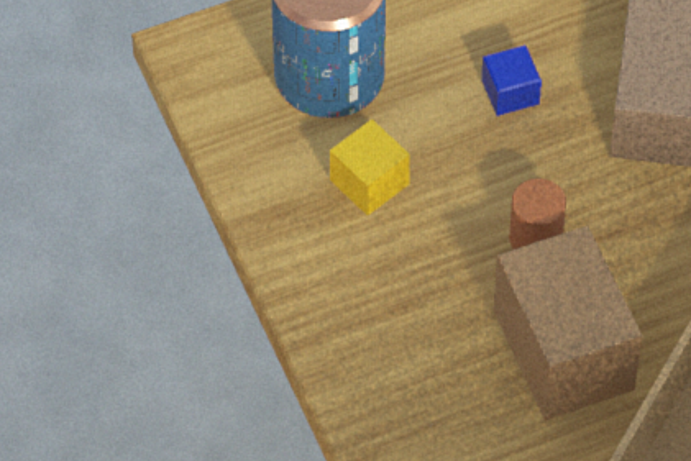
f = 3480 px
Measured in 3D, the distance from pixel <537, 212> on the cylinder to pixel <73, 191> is 1.22 m.
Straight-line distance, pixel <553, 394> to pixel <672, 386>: 0.07 m.
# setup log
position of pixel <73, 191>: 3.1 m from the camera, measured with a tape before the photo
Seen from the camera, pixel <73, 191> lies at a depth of 3.1 m.
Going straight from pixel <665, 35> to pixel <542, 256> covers 0.18 m.
